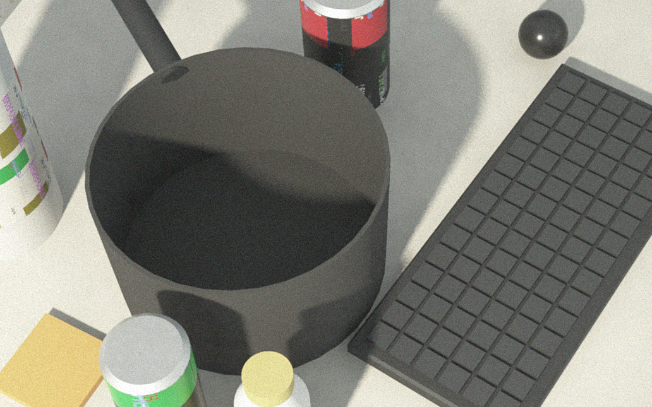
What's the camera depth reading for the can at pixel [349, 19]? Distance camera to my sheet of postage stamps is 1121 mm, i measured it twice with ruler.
889 mm
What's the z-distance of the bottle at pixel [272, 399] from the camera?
726 mm
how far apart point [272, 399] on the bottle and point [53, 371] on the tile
207 mm
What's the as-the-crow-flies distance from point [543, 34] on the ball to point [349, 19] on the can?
179 mm
